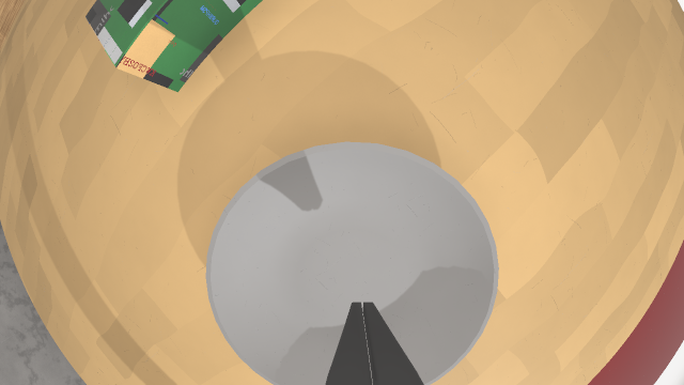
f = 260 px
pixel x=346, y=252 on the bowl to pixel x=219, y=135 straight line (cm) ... 10.5
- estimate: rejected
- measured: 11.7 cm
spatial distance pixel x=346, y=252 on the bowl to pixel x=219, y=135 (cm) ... 11.7
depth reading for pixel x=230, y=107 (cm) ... 16.4
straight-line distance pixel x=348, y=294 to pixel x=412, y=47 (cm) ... 17.2
